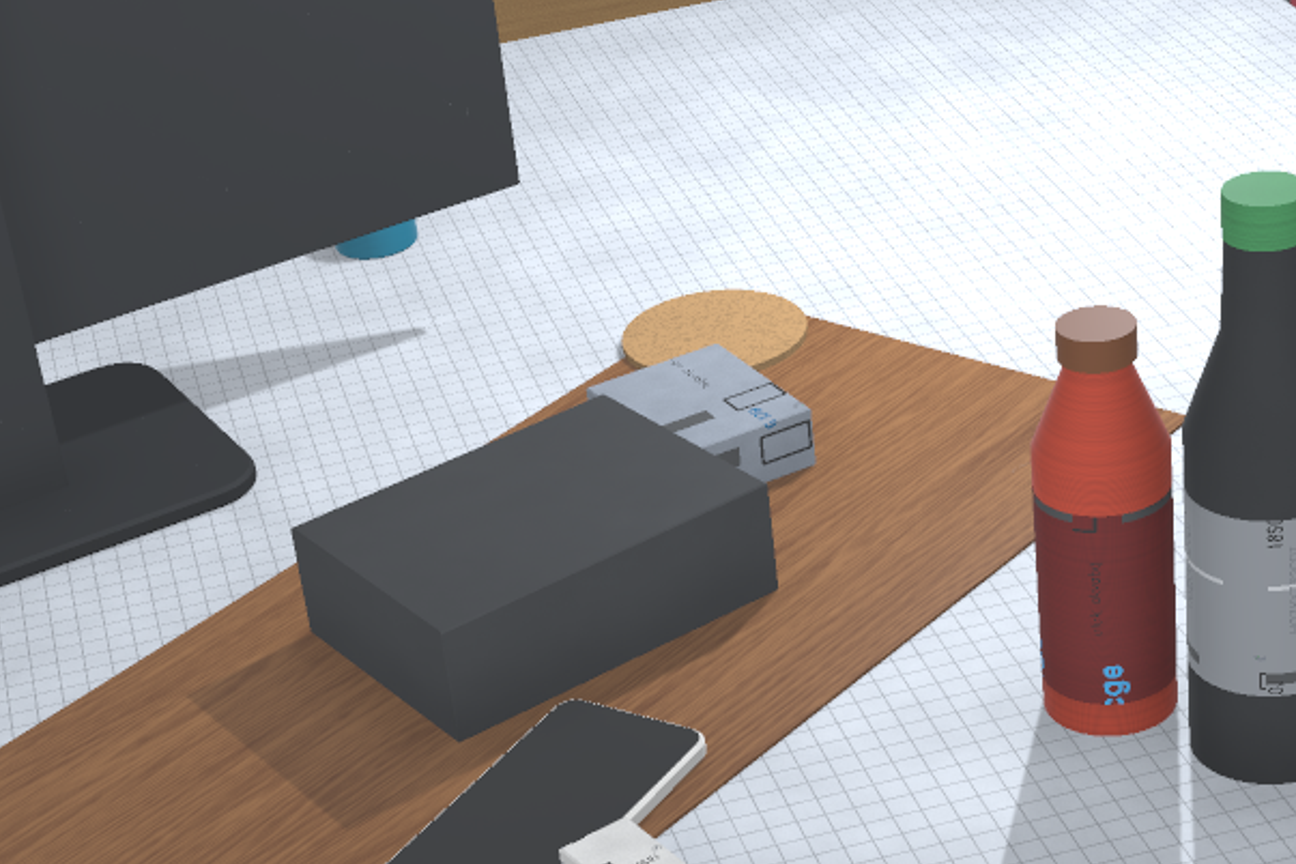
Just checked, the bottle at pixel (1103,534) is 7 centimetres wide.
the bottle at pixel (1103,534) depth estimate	151 centimetres
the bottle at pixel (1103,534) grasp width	7 centimetres
